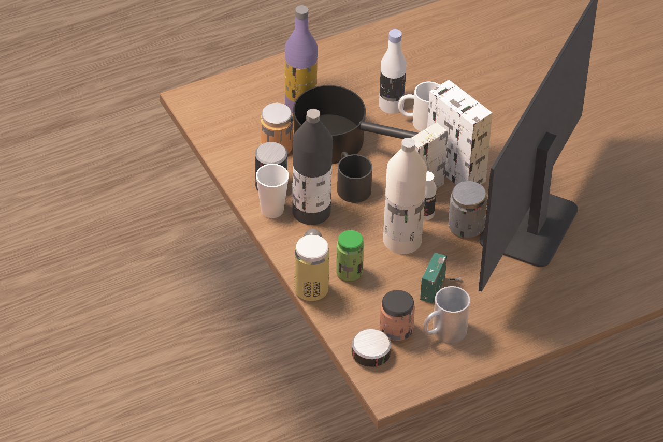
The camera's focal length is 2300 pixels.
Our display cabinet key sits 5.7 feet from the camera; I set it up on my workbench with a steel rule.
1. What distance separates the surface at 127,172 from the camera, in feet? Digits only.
20.8
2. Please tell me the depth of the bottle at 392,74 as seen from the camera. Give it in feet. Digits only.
17.7
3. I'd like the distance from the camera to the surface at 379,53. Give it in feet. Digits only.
18.5
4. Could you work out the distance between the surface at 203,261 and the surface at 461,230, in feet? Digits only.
3.7
